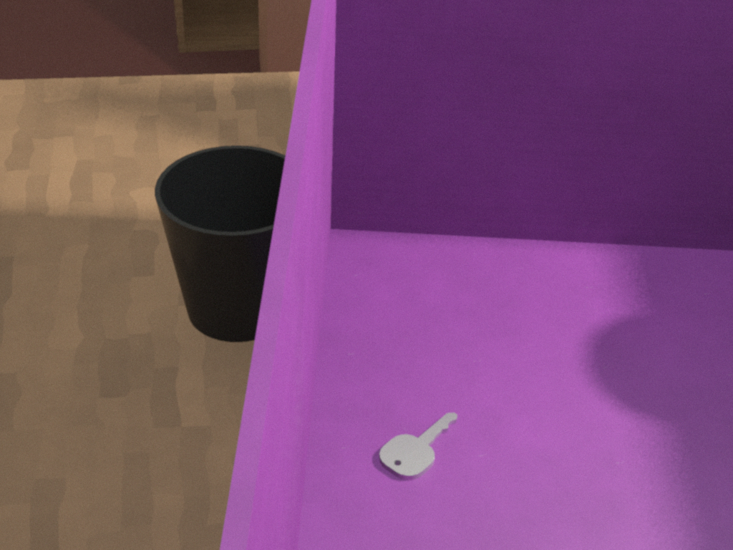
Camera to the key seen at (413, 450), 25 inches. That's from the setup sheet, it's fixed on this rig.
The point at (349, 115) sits 29 inches from the camera.
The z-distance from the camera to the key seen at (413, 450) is 25 inches.
